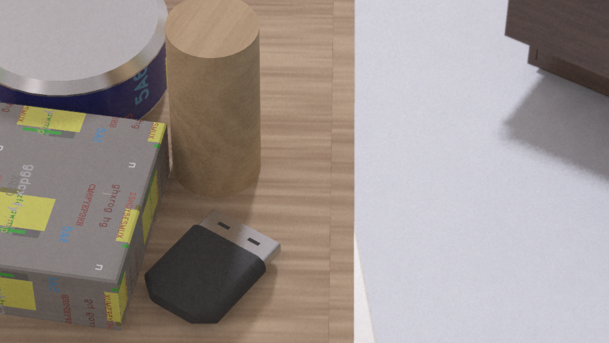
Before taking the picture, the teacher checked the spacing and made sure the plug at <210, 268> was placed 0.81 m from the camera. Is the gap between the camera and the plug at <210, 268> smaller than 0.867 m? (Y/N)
Y
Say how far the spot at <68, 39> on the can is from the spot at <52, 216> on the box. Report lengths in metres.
0.101 m
